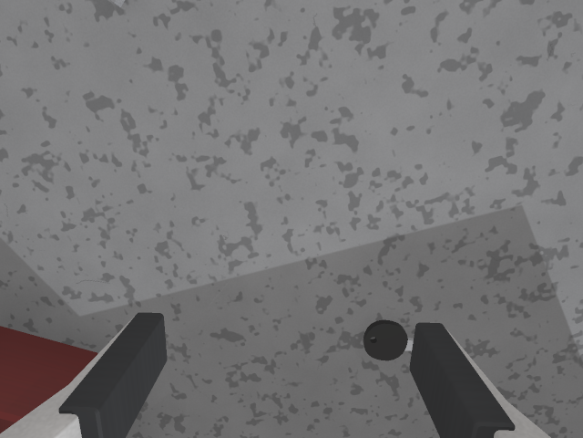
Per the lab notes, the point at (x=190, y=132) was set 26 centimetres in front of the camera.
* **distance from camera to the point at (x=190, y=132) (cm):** 26
